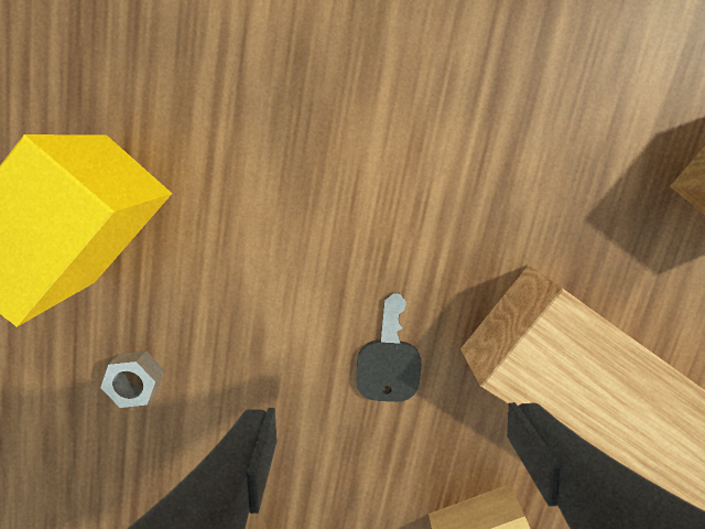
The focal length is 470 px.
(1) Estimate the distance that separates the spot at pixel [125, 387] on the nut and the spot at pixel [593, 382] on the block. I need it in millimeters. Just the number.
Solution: 181
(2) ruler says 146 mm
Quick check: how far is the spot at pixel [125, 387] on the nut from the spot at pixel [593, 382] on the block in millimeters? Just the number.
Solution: 146
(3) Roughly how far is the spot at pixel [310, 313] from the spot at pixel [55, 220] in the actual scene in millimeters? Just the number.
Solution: 76
